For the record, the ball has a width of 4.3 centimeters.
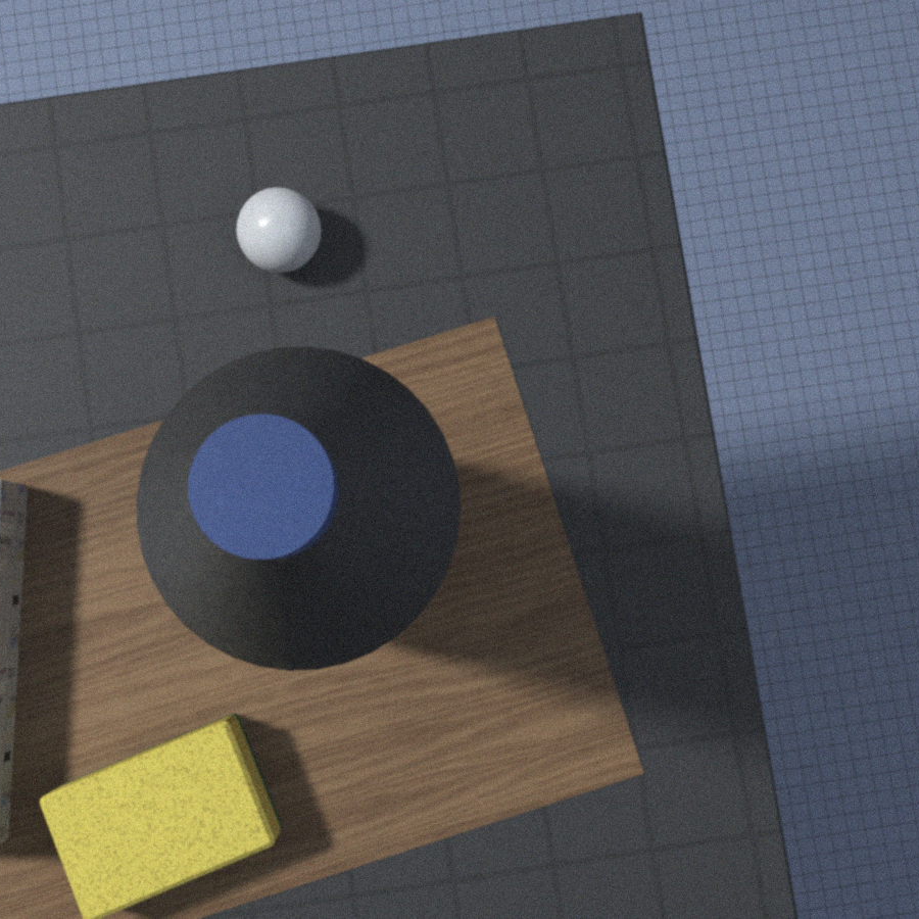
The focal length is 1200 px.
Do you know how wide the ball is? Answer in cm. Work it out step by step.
True span ≈ 4.3 cm (your figure)
Answer: 4.3 cm
